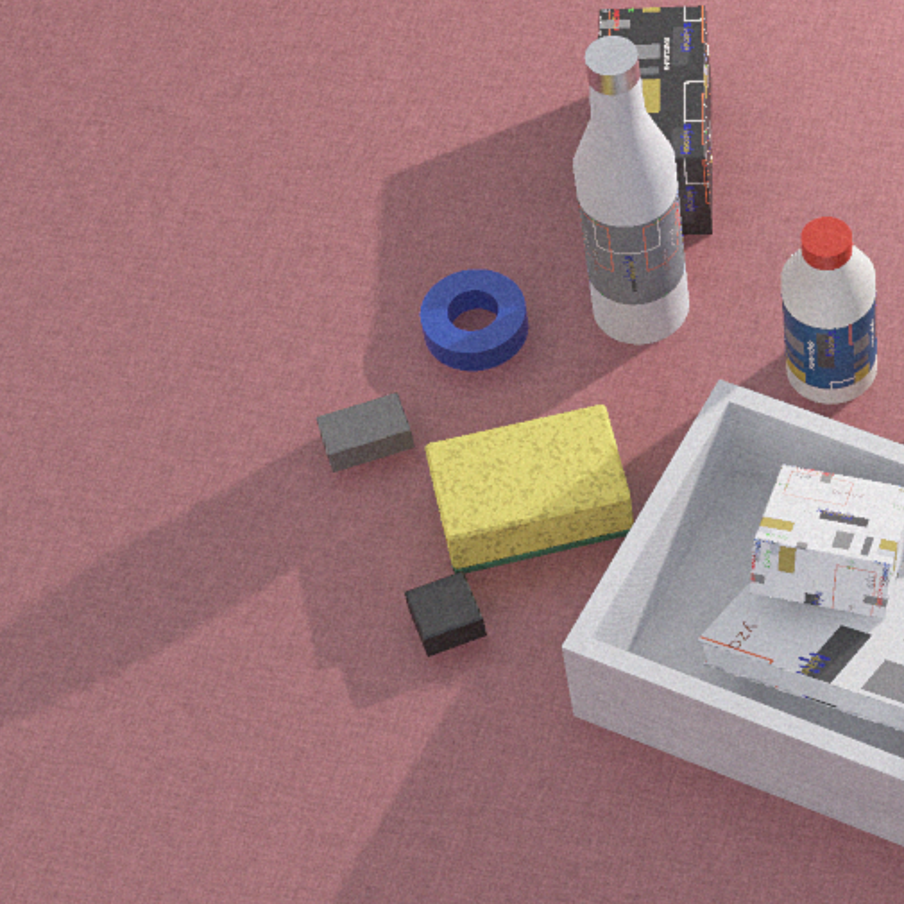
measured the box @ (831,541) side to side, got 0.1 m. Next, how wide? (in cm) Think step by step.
Real size ≈ 10.0 cm (given)
No estimate is needed, so the answer is 10.0 cm.
